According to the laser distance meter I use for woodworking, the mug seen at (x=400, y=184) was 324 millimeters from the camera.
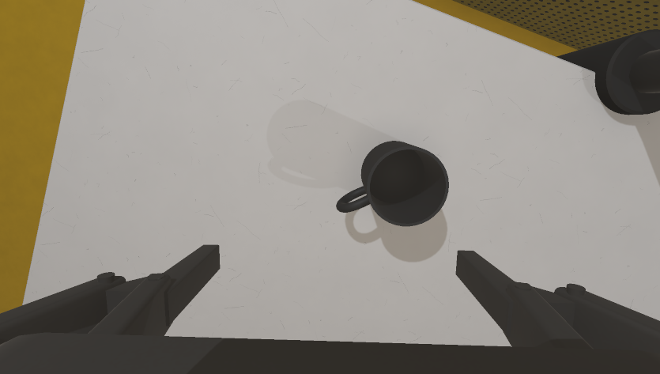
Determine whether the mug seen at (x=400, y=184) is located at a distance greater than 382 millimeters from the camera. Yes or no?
no
